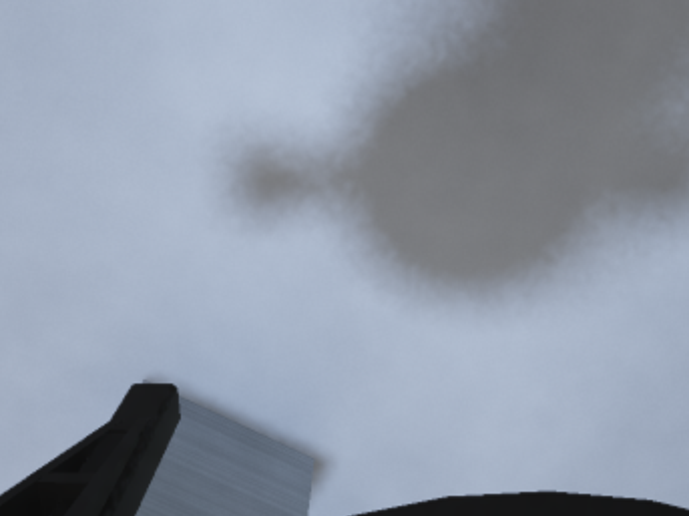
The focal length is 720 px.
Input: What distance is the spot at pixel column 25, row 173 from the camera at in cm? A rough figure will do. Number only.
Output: 21
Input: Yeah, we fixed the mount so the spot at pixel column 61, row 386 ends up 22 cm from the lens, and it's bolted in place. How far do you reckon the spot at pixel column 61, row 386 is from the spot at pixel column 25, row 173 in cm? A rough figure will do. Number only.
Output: 7
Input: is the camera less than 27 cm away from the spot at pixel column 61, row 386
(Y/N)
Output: Y.
